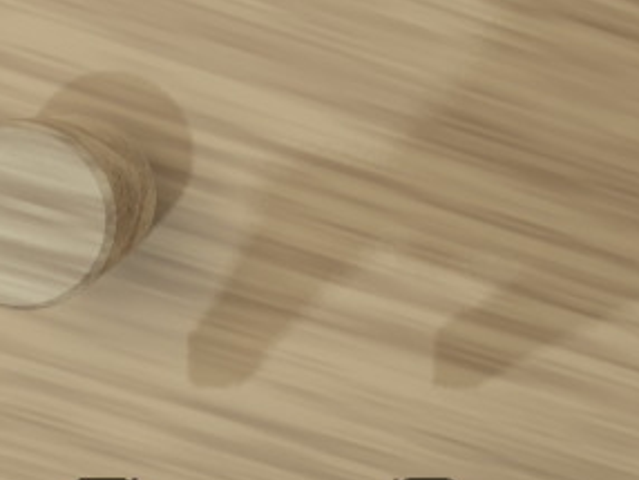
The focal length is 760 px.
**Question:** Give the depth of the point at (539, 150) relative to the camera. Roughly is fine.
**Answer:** 0.15 metres

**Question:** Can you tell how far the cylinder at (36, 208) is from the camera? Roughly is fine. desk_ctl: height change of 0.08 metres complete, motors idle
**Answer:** 0.12 metres

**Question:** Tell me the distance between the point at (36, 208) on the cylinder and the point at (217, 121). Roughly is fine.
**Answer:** 0.04 metres

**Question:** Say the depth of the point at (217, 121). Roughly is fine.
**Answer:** 0.15 metres

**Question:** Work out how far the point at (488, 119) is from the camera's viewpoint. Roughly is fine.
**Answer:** 0.14 metres

